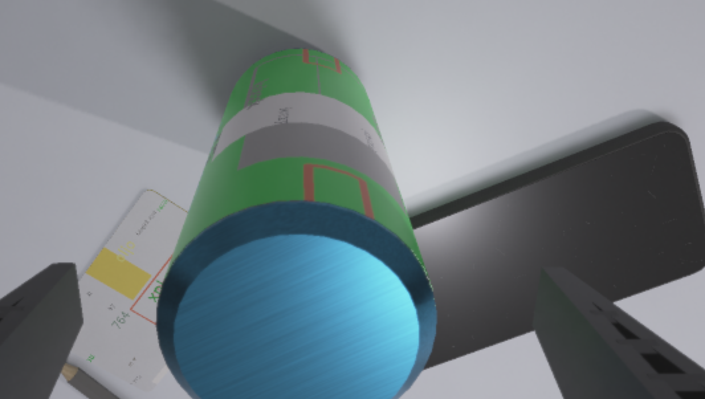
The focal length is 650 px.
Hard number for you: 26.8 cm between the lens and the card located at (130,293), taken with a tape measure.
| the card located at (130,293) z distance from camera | 26.8 cm. |
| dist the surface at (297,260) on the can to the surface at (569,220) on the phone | 17.4 cm. |
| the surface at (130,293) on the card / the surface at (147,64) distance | 9.8 cm. |
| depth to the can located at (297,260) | 11.3 cm. |
